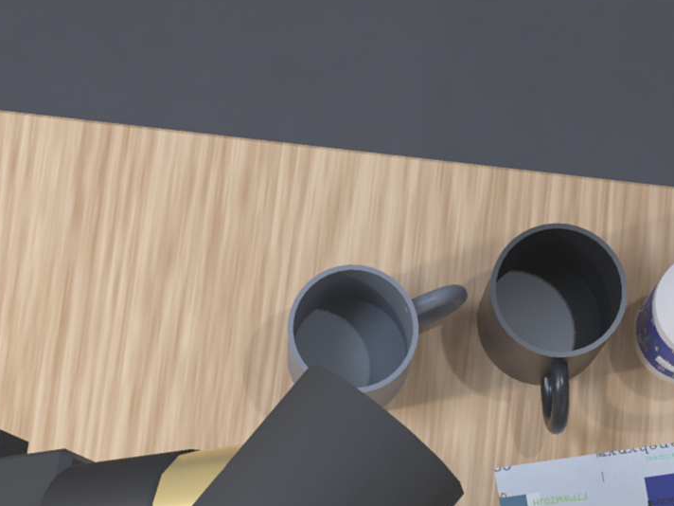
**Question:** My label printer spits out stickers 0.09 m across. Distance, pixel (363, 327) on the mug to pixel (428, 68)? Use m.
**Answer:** 0.97

